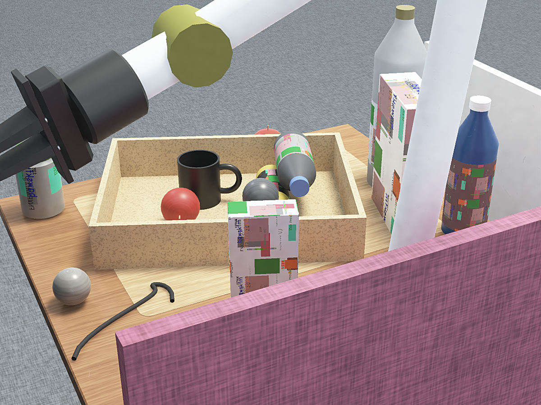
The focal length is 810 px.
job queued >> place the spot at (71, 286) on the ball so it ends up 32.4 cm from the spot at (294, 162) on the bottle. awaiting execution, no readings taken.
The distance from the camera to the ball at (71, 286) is 108.7 cm.
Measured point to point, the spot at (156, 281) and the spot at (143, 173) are 32.8 cm apart.
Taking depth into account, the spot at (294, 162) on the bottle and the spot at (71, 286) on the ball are 39.8 cm apart.
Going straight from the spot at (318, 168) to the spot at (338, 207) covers 13.3 cm.
